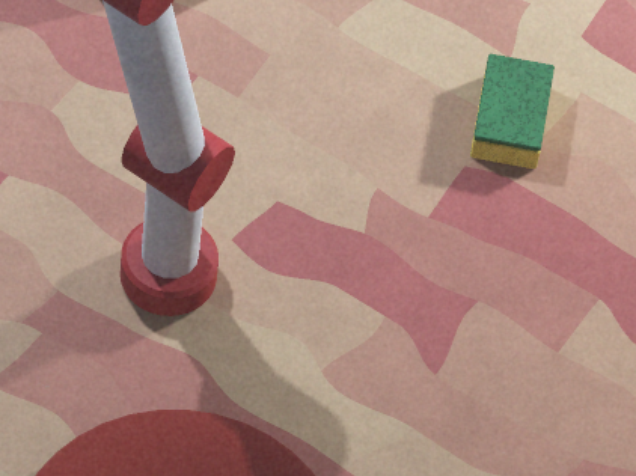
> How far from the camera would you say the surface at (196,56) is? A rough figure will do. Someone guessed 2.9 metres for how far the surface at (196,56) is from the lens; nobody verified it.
About 3.1 metres
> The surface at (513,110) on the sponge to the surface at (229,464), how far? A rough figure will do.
About 0.4 metres
